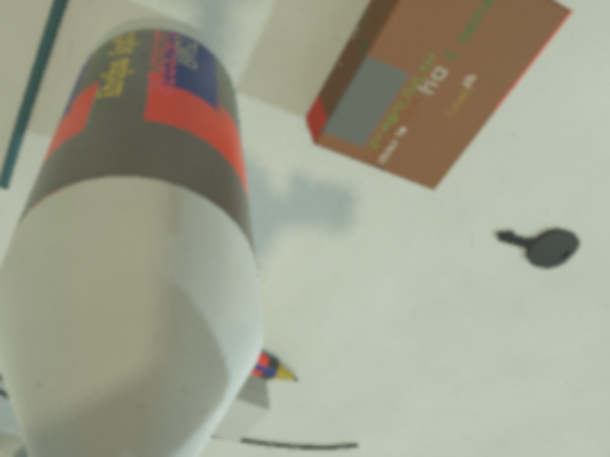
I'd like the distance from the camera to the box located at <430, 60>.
23.9 cm.
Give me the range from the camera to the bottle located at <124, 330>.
11.1 cm.
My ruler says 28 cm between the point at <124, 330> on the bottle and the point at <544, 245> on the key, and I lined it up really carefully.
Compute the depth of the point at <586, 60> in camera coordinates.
28.4 cm.
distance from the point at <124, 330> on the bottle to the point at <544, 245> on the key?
28 cm.
